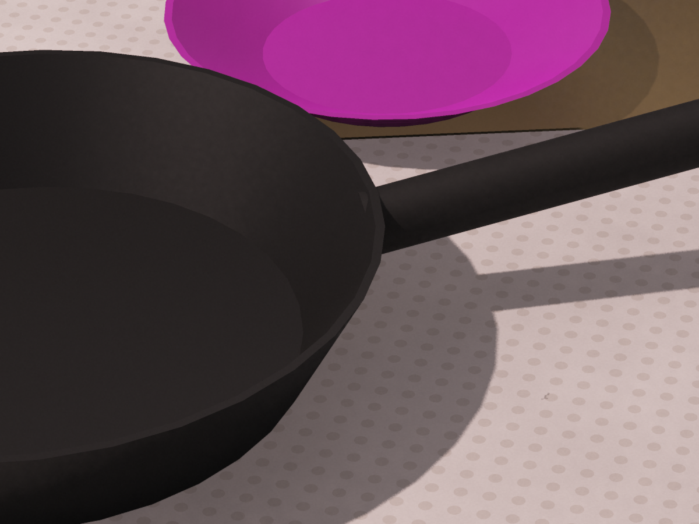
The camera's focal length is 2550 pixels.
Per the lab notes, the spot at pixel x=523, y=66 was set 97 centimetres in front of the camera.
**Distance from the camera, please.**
97 centimetres

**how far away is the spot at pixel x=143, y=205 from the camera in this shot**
Roughly 89.9 centimetres

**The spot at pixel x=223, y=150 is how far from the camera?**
Roughly 89 centimetres

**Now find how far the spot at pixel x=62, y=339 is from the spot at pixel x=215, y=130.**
Roughly 10.4 centimetres

